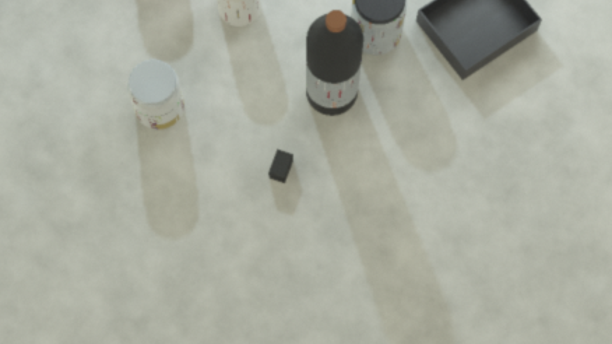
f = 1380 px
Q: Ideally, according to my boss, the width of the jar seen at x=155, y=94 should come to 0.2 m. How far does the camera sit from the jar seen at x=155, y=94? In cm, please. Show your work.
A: Real size ≈ 8.1 cm
Opposite edges: (131, 102), (179, 86)
Size in the image = √((179 − 131)² + (102 − 86)²) = 51 px
Distance from the camera = focal length × real size / size in the image = 1380 × 8.1 / 51 = 219.2 cm
